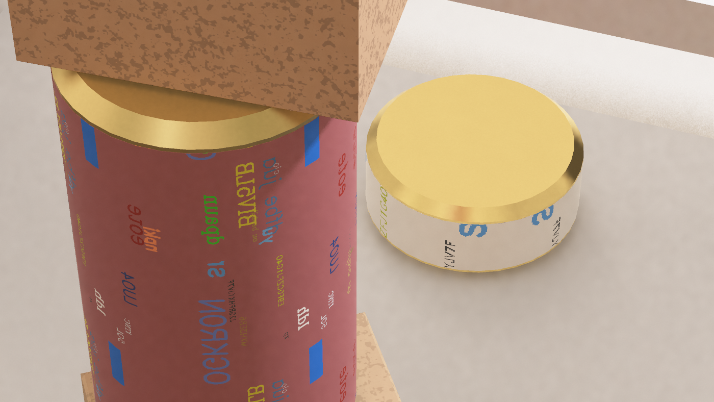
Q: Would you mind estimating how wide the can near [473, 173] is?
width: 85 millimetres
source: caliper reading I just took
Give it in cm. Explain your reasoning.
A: Physical size = 8.5 cm (given)
There's nothing to calculate: the width is 8.5 cm.
